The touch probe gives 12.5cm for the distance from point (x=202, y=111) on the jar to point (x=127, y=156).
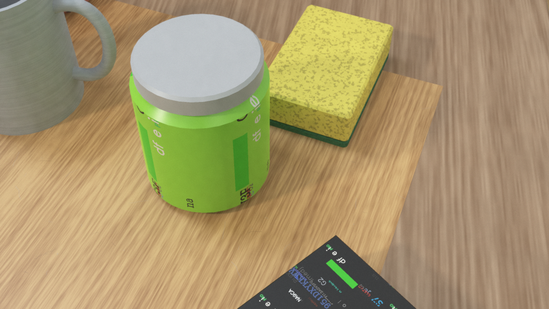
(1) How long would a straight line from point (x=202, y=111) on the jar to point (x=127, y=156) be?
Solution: 12.5cm.
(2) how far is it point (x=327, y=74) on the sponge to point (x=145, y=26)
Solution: 17.8cm.
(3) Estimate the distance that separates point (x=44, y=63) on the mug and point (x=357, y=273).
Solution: 25.3cm.
